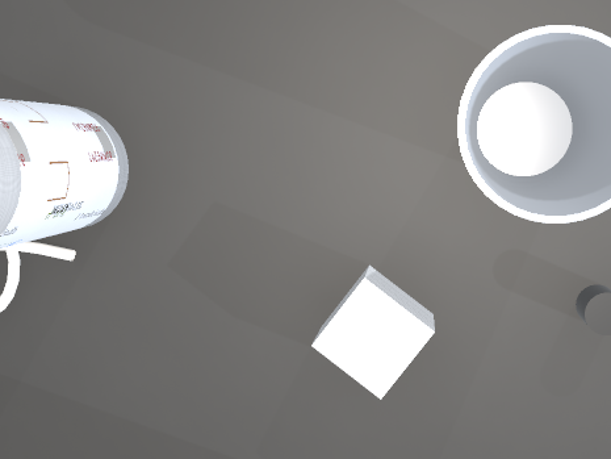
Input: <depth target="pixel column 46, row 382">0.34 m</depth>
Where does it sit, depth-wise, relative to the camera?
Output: Using the given value, 0.34 m.
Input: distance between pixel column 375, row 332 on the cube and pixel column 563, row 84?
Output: Straight line: 0.11 m.
